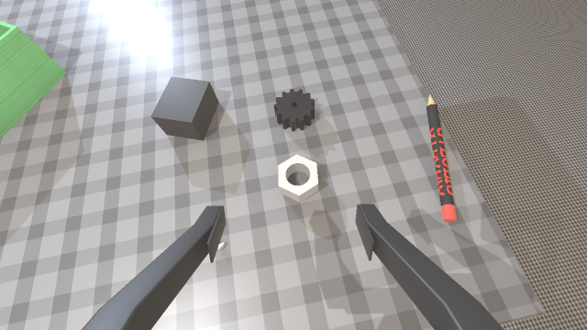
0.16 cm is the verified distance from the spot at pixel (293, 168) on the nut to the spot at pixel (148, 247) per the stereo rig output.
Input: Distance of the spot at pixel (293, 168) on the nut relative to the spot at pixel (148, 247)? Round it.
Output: 0.16 cm can't be right. It looks like about 0.16 m.
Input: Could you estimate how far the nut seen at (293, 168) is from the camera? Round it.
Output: Looks like 0.28 m.
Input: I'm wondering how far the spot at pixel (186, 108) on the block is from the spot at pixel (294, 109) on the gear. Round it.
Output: The distance is about 0.12 m.
